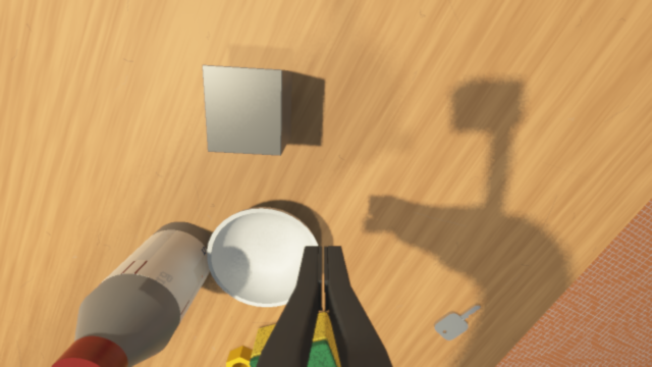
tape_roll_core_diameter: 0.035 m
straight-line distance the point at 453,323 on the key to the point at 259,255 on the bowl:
0.188 m
